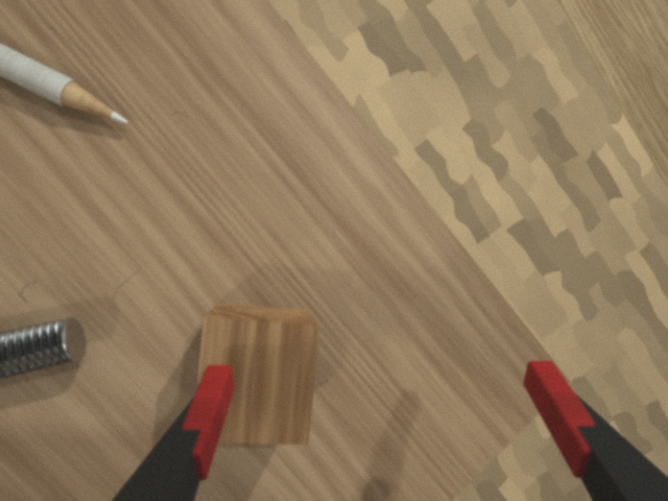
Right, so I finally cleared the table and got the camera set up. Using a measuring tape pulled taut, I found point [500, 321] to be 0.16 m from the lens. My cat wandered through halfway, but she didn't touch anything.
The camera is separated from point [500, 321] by 0.16 m.
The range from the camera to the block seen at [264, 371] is 0.115 m.
